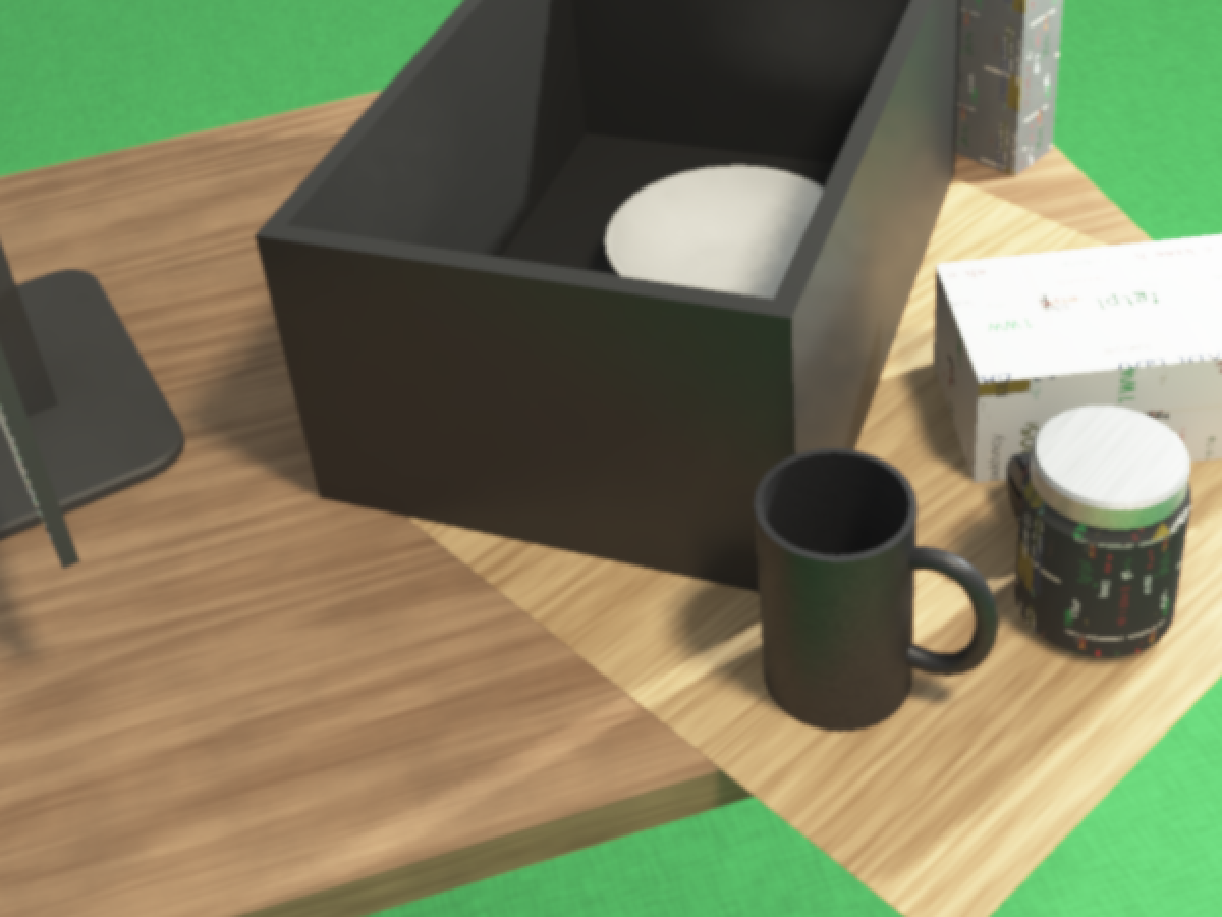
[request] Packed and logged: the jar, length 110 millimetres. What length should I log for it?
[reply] 110 millimetres
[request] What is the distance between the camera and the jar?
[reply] Around 724 millimetres
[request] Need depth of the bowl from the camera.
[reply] Around 1059 millimetres
